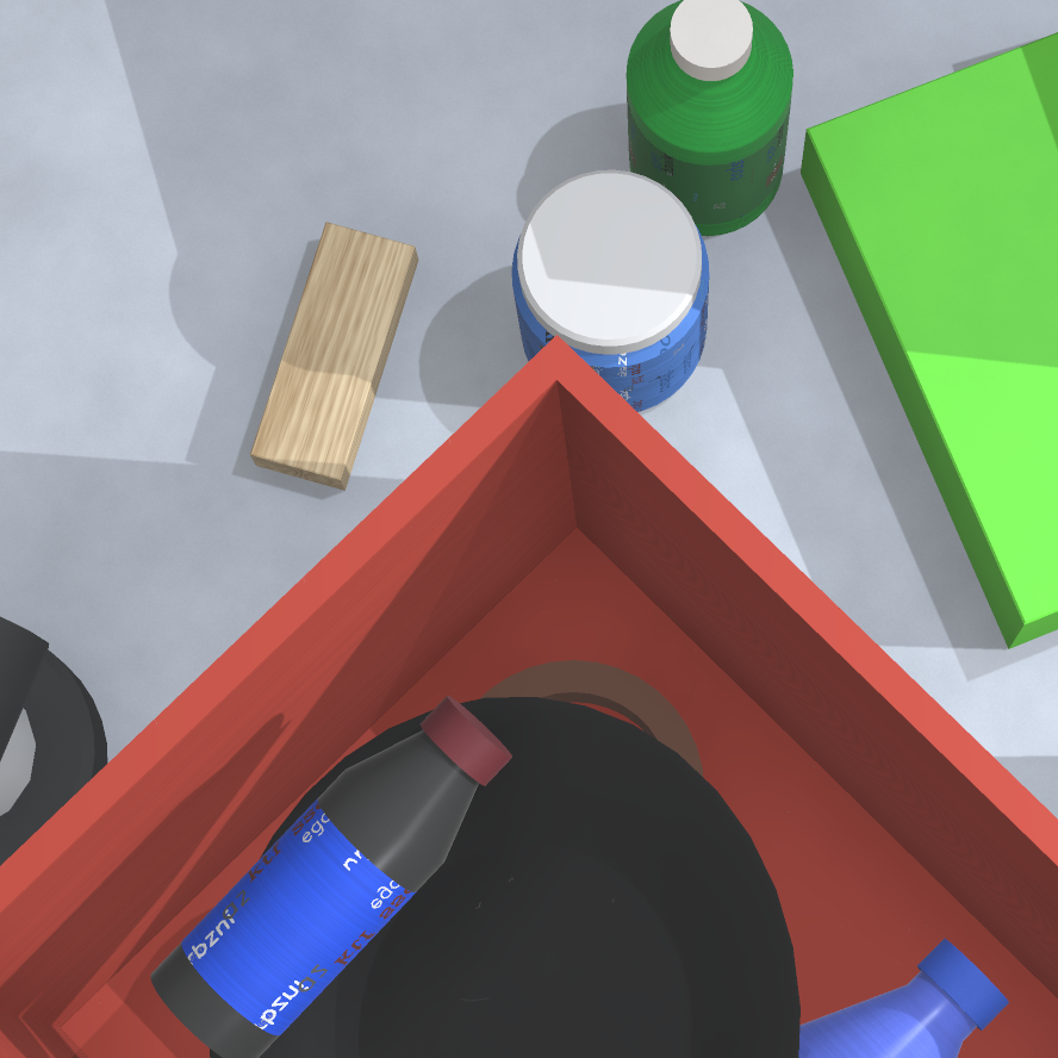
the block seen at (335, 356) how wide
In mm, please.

~40 millimetres

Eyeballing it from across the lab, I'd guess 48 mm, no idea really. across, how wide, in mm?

~40 millimetres

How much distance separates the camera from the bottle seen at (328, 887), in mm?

~947 millimetres

